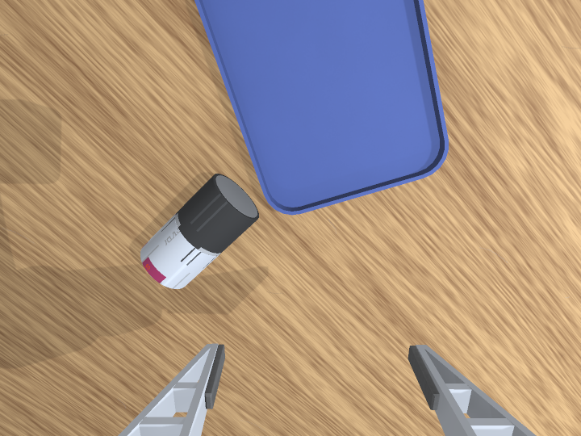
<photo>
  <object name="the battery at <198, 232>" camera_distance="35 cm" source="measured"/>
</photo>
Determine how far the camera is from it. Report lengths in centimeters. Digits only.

35

